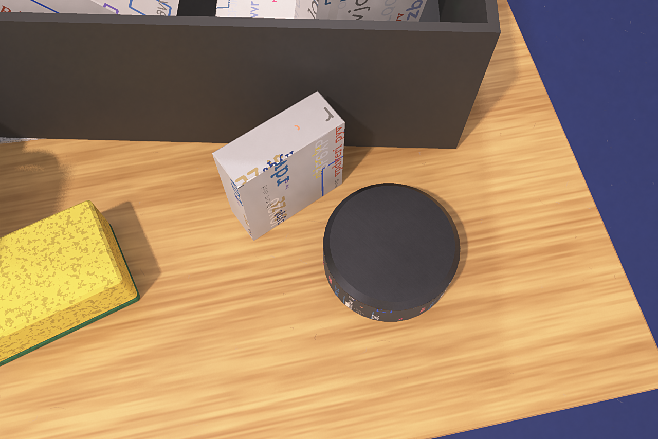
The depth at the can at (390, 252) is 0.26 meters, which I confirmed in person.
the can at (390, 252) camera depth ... 0.26 meters
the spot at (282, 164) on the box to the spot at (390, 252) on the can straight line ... 0.061 meters
